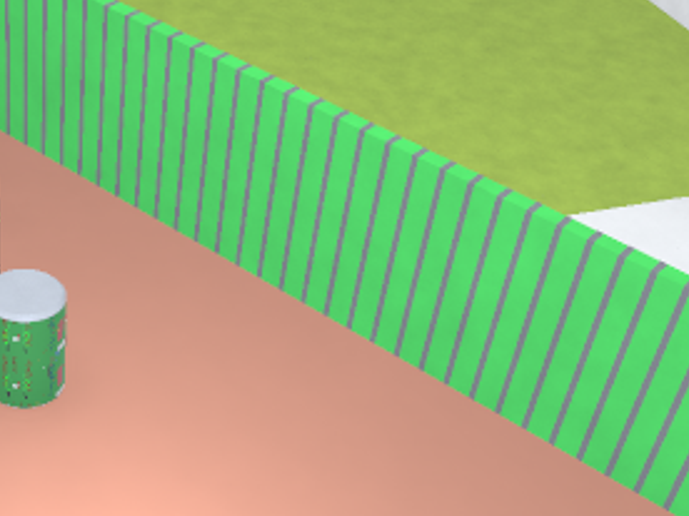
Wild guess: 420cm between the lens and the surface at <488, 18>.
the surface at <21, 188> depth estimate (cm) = 143
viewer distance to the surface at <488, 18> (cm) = 347
